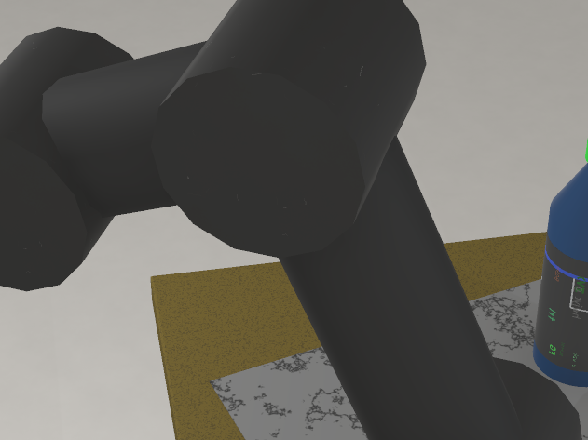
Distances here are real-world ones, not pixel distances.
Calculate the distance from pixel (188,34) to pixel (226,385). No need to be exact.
234 centimetres
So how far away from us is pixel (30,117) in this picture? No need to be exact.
74 centimetres
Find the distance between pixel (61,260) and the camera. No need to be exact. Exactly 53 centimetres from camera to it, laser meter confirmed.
53 centimetres
